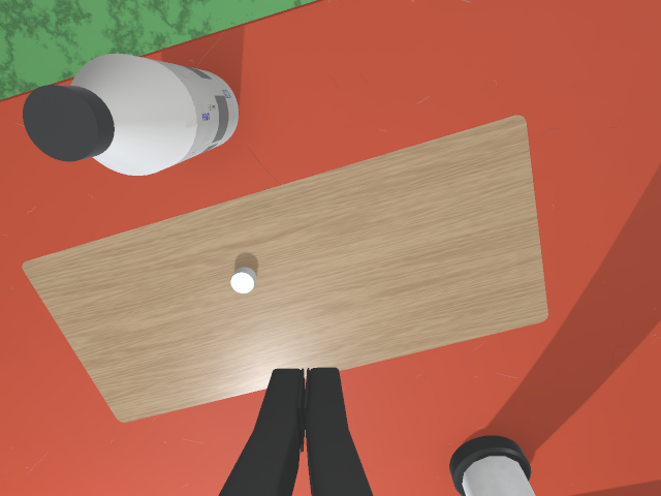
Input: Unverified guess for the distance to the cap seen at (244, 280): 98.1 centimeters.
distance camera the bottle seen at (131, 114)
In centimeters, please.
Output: 18.4cm.
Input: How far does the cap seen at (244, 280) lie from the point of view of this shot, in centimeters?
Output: 37.5cm.
